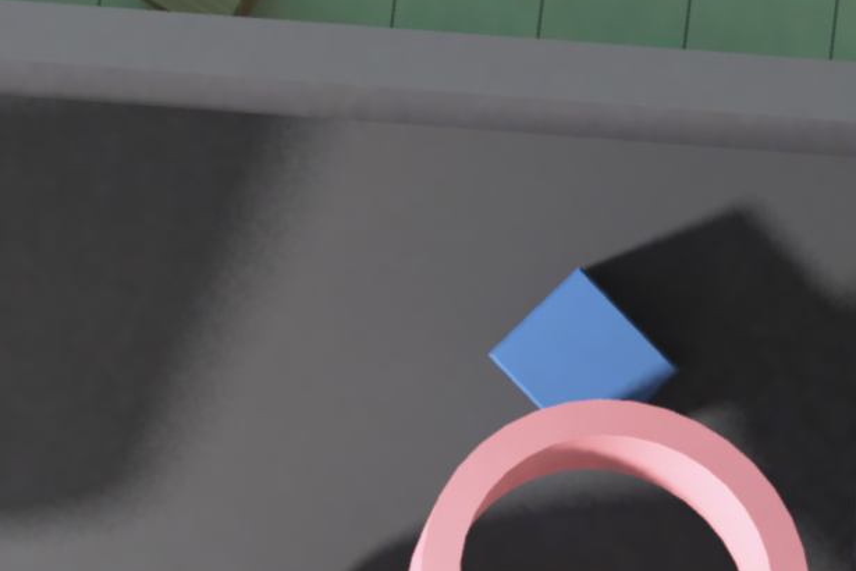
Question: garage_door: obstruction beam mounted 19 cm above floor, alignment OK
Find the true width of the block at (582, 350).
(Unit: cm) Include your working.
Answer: Depth ≈ 115.5 cm
Endpoints: (539, 405), (629, 318)
Span in the image = √((629 − 539)² + (405 − 318)²) = 125 px
Focal length ≈ 4670 px
Real span = depth × span in the image ÷ focal length = 115.5 × 125 ÷ 4670 = 3.1 cm
